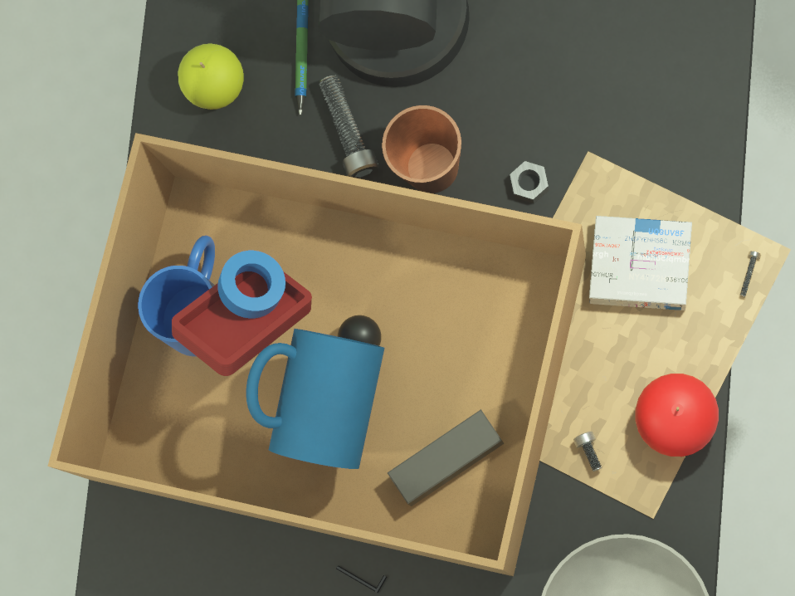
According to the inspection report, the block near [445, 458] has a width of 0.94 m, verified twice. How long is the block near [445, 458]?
0.1 m
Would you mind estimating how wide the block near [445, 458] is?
I think there's been a mix-up: it looks like 0.04 m, not 0.94 m.
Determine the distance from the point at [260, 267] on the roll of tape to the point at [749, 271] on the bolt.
0.44 m
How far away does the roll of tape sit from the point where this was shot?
1.57 m
